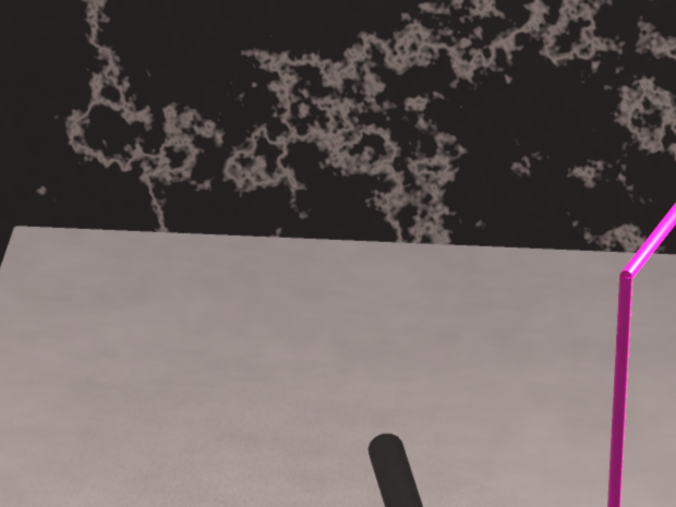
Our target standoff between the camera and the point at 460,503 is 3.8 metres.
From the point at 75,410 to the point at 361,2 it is 2 metres.
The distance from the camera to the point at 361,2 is 5.5 metres.
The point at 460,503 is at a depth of 3.5 metres.
